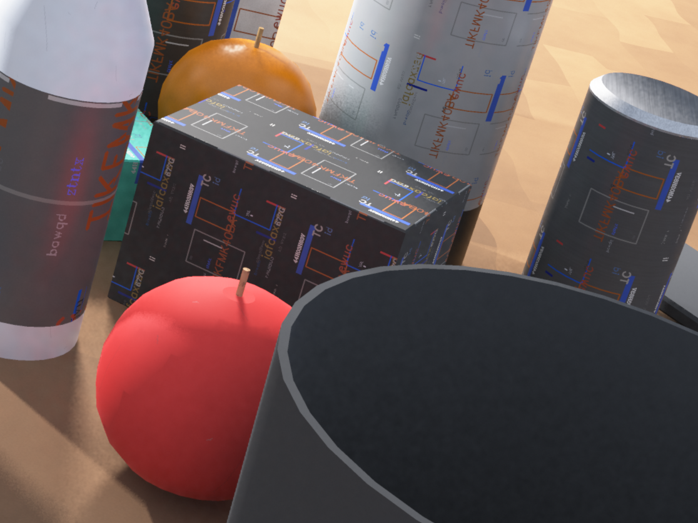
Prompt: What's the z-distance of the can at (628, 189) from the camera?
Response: 860 millimetres

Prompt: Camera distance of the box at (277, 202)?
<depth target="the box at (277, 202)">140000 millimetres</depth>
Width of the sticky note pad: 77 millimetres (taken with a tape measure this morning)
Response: 140000 millimetres can't be right. It looks like about 771 millimetres.

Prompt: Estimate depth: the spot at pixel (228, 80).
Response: 917 millimetres

